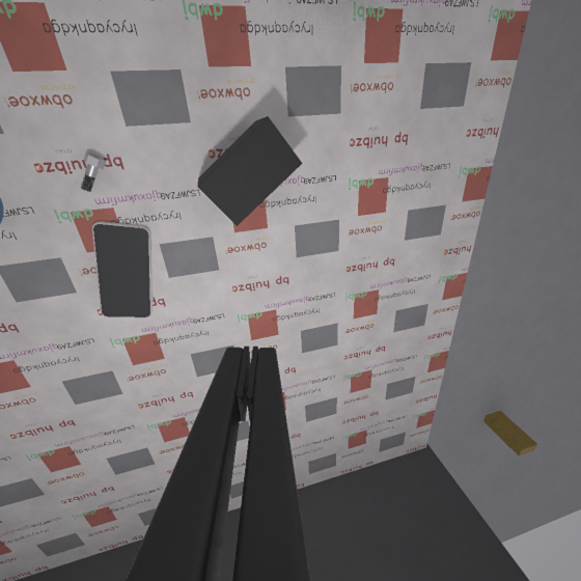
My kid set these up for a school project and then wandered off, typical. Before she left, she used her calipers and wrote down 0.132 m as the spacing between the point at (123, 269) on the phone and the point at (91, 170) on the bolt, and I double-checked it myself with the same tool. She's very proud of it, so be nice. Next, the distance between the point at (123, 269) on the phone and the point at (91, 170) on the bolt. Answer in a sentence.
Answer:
It's 0.132 m.
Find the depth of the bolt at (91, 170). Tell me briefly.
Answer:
Depth: 0.356 m.
